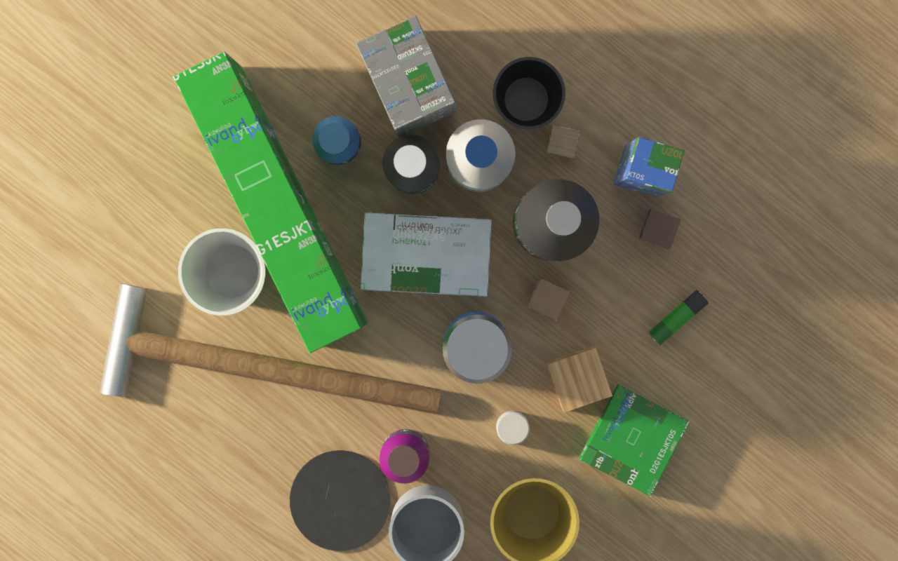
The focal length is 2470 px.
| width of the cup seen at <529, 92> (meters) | 0.07 |
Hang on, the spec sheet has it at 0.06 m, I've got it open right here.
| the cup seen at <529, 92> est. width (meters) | 0.06 |
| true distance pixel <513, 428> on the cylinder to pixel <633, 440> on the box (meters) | 0.1 |
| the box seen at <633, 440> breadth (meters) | 0.07 |
